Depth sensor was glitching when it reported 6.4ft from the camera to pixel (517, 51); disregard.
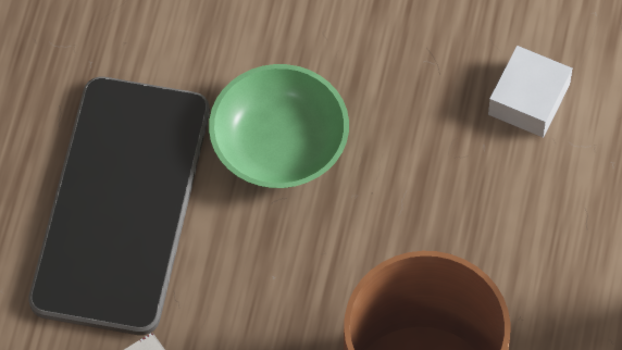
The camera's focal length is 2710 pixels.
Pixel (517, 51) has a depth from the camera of 5.1ft.
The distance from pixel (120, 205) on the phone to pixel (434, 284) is 0.6ft.
